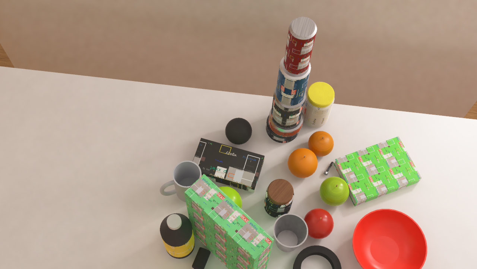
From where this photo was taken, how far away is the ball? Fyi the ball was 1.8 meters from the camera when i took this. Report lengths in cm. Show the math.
Depth = 180.0 cm (from the question)
Answer: 180.0 cm
